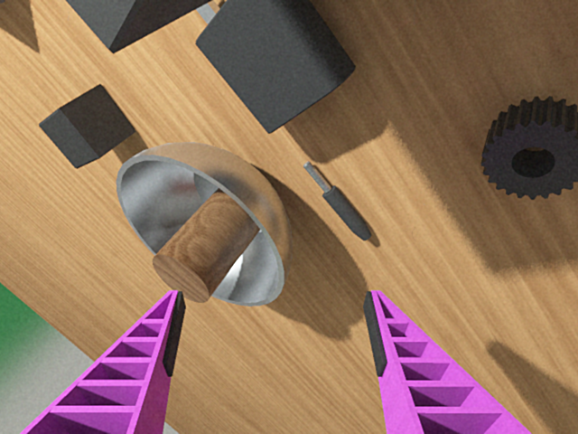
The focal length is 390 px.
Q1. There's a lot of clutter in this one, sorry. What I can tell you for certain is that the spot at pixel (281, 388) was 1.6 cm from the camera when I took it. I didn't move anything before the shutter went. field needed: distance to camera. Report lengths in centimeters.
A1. I think there's been a mix-up: it looks like 41.4 cm, not 1.6 cm.

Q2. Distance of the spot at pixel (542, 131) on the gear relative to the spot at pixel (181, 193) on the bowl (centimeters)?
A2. about 18.6 cm

